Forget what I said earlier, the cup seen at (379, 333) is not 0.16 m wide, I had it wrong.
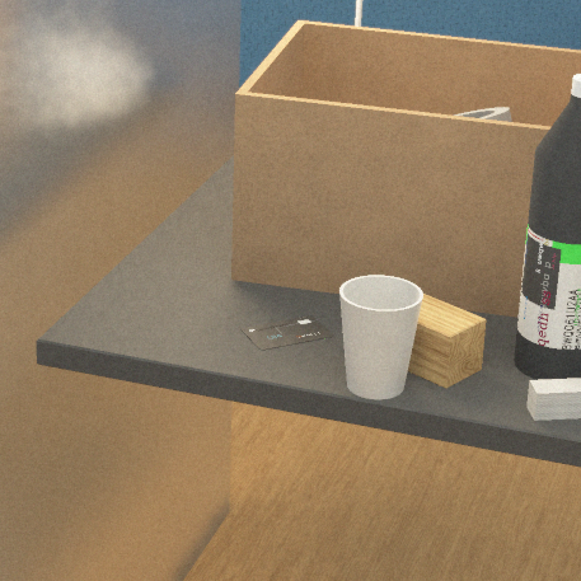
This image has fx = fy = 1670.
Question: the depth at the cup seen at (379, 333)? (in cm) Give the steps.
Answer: Physical size ≈ 6.8 cm
Opposite edges: (343, 336), (413, 336)
Apparent size = 413 − 343 = 70 px
Distance from the camera = focal length × physical size / apparent size = 1670 × 6.8 / 70 = 162.2 cm
